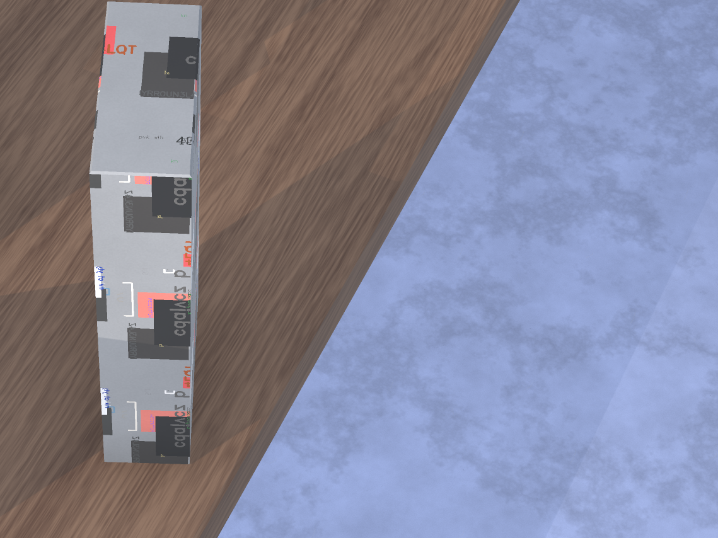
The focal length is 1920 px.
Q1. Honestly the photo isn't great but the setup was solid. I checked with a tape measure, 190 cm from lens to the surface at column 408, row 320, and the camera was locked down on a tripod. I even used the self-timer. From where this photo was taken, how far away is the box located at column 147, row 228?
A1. 64.3 cm

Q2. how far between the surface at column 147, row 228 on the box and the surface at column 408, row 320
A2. 126.5 cm

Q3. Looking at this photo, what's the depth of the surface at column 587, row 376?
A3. 187.2 cm

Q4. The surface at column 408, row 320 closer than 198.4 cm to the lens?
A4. Yep

